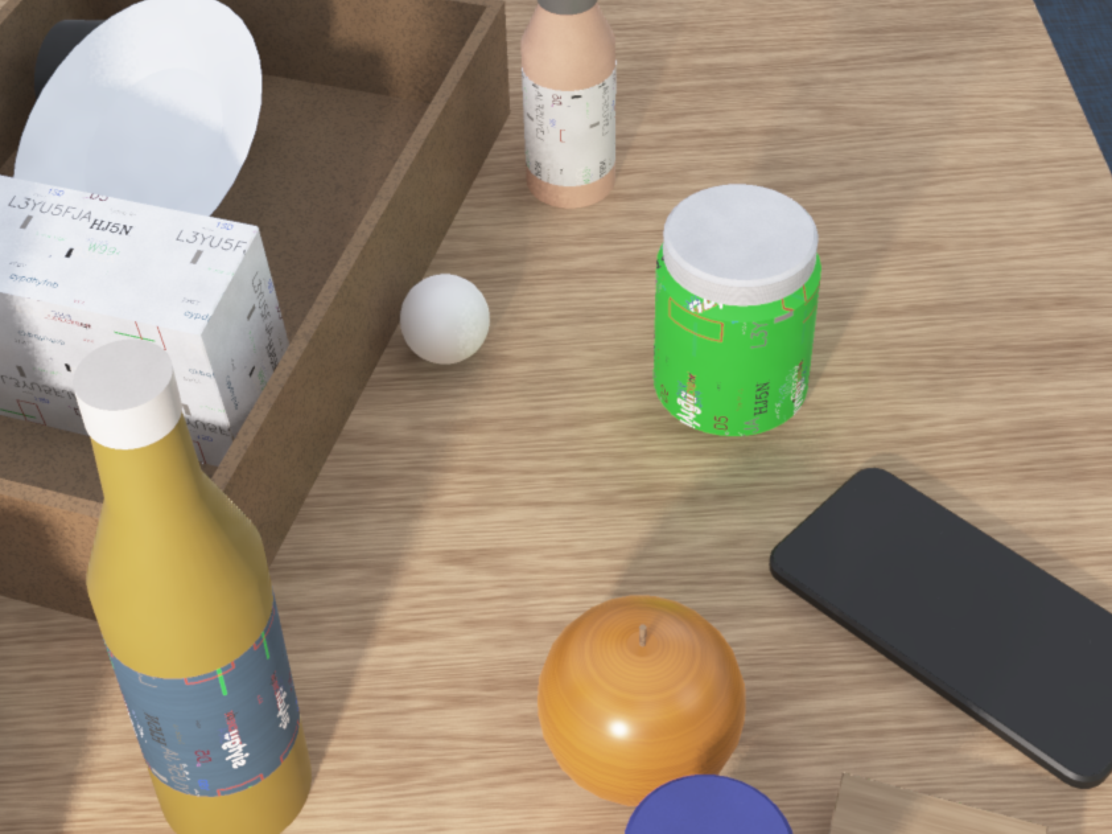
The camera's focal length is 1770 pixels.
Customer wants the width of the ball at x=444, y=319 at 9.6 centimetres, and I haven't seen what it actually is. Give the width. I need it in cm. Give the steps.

Distance ≈ 83.3 cm
Edges: (400, 319), (489, 319)
Span in the image = 489 - 400 = 89 px
Actual span = distance × span in the image / focal length = 83.3 × 89 / 1770 = 4.2 cm
